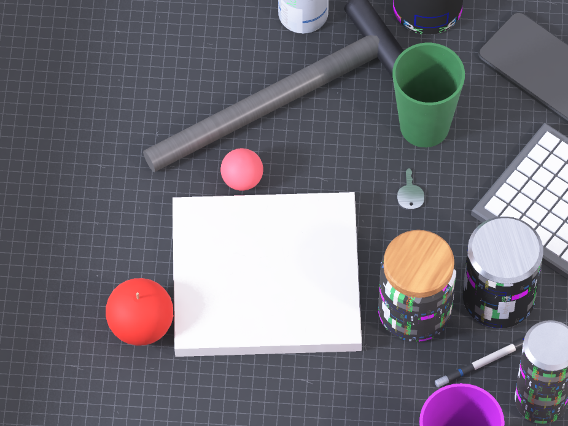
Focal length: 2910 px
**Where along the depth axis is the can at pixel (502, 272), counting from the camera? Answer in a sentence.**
The distance from the camera to the can at pixel (502, 272) is 9.3 feet.

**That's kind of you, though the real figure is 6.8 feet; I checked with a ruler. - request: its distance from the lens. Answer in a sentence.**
The camera sees the can at pixel (502, 272) at a depth of 6.8 feet.

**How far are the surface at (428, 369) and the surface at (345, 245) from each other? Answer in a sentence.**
The distance from the surface at (428, 369) to the surface at (345, 245) is 0.4 feet.

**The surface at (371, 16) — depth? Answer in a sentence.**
The distance from the camera to the surface at (371, 16) is 7.4 feet.

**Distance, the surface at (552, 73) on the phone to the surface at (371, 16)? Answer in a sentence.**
A string stretched from the surface at (552, 73) on the phone to the surface at (371, 16) would measure 0.5 feet.

